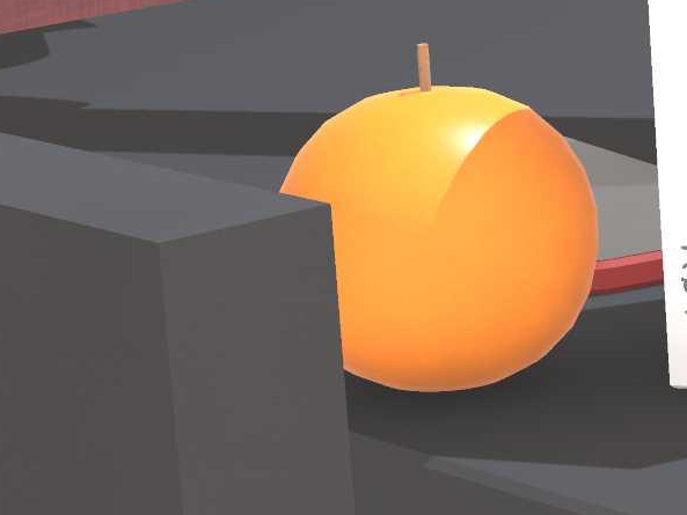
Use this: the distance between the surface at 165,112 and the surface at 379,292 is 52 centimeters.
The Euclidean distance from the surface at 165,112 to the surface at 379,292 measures 52 centimeters.
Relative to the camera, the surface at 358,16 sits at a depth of 170 centimeters.
